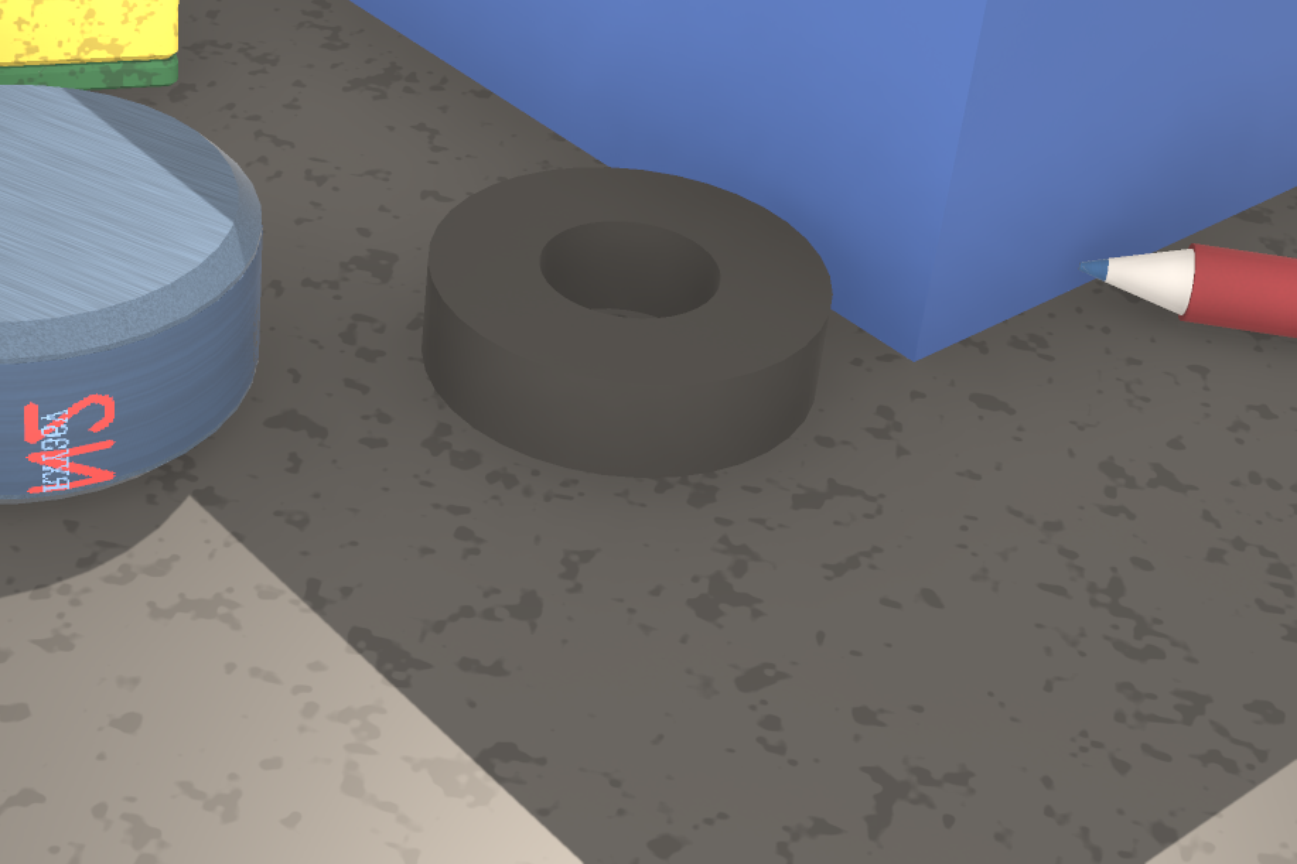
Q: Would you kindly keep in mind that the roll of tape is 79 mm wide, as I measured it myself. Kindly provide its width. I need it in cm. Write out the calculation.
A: Physical size = 7.9 cm (from the question)
There's nothing to calculate: the width is 7.9 cm.
